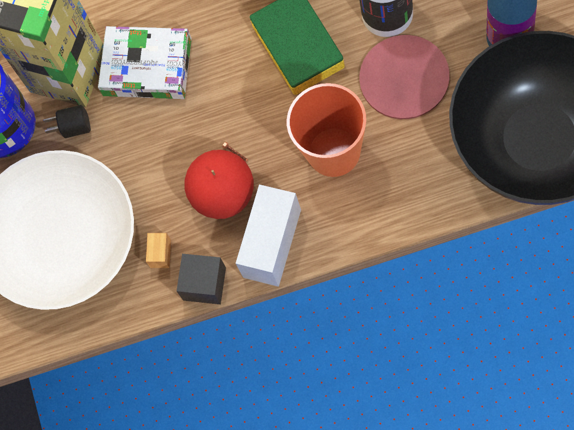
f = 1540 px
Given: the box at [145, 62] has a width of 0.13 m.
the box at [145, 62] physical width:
0.13 m
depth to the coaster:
2.22 m
